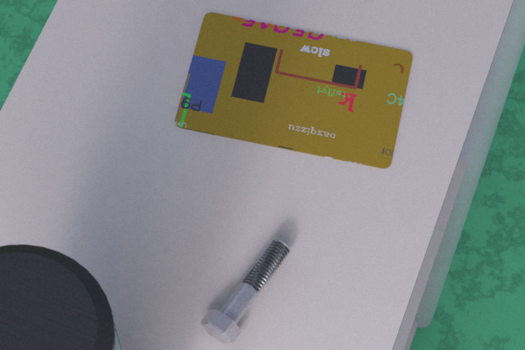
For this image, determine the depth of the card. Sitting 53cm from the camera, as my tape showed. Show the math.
Depth = 53.0 cm (as stated)
Answer: 53.0 cm
